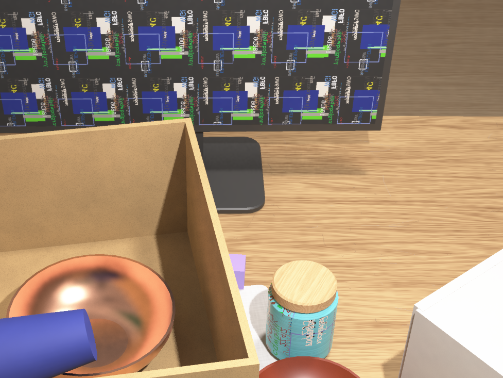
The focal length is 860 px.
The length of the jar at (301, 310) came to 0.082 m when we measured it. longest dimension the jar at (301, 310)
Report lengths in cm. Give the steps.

Real span ~ 8.2 cm (given)
There's nothing to calculate: the length is 8.2 cm.
